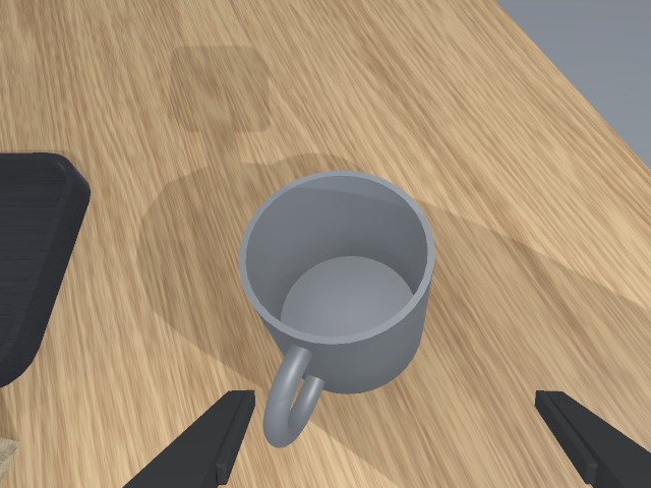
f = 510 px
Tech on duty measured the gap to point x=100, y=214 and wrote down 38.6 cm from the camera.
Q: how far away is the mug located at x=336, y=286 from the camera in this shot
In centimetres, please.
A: 33.2 cm
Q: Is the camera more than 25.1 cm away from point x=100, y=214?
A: yes
